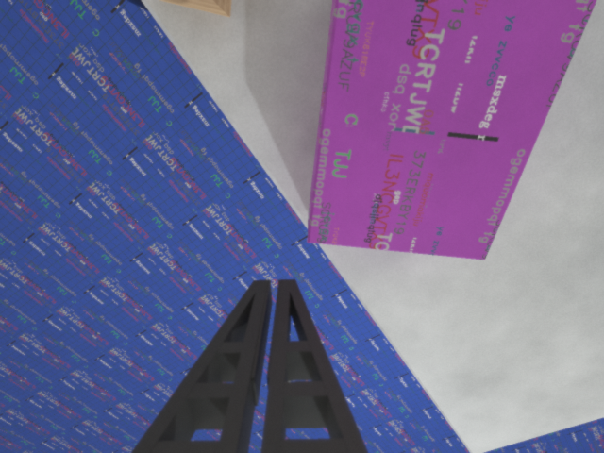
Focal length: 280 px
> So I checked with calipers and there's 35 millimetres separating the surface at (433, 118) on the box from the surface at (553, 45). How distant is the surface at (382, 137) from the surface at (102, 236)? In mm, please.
1266 millimetres.
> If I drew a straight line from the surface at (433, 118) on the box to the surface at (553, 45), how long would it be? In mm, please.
35 millimetres.
